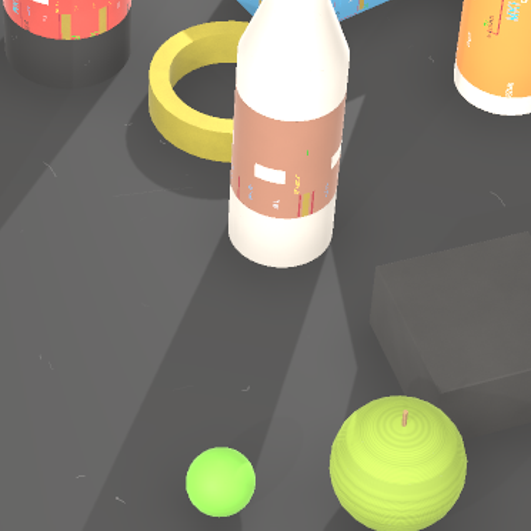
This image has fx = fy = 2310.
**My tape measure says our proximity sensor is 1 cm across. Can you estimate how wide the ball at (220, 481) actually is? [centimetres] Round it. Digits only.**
3

